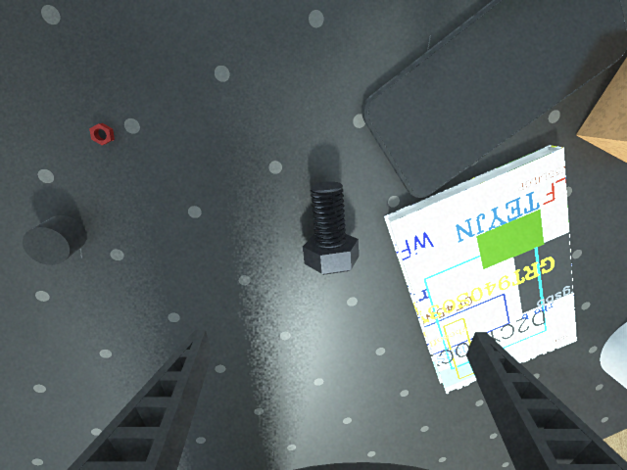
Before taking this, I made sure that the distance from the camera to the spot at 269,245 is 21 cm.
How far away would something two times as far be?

42 cm.

